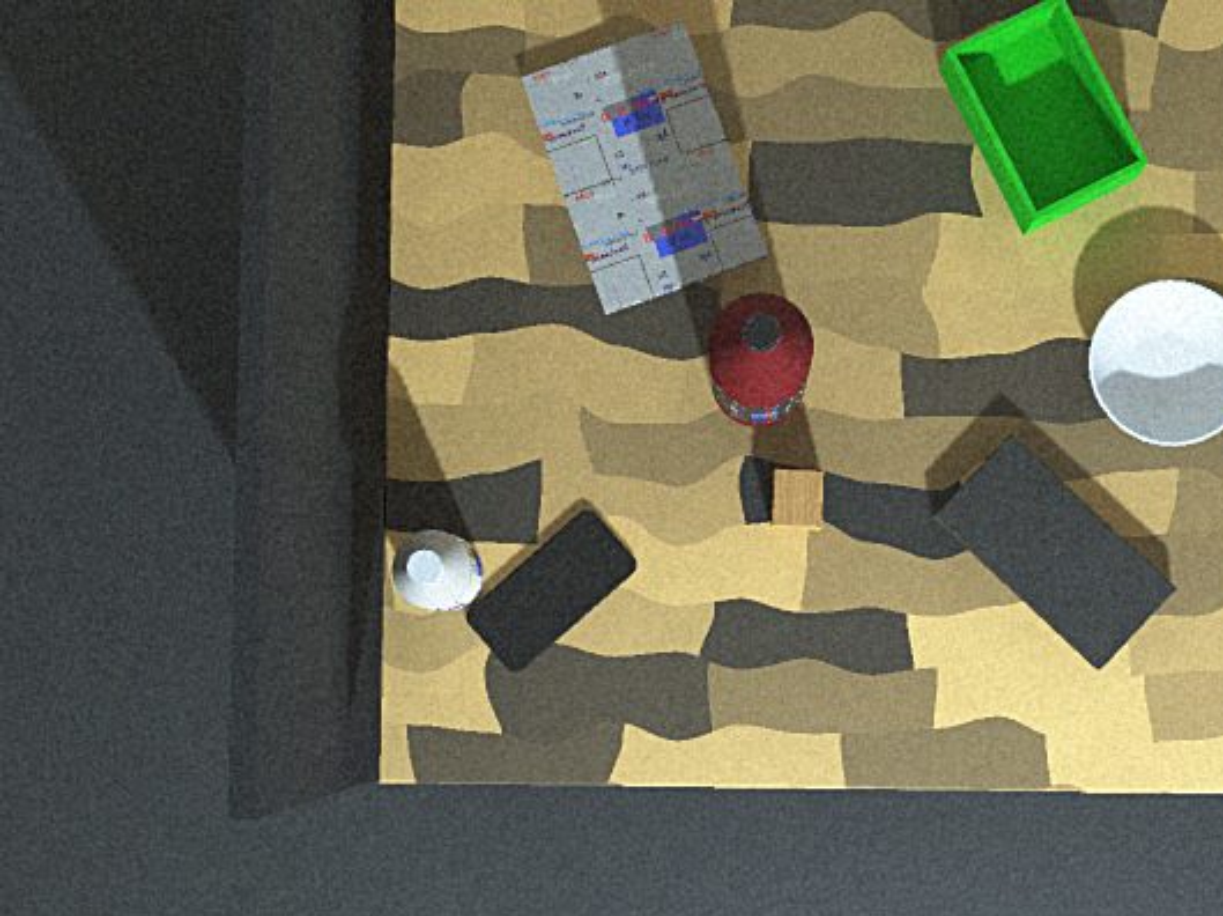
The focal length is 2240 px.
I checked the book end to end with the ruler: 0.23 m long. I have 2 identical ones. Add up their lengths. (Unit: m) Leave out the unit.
0.46

